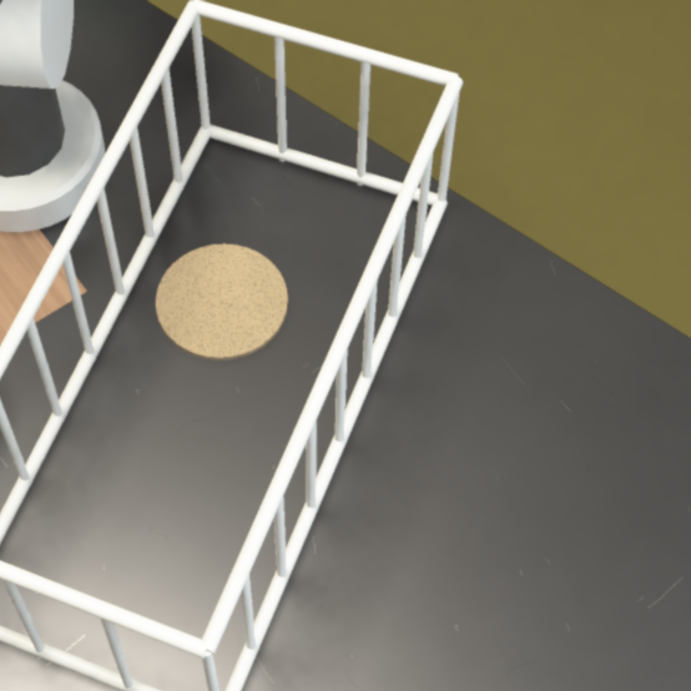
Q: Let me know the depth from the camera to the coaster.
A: I'd estimate 108.8 cm.
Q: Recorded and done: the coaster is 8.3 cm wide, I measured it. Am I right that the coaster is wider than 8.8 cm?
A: no
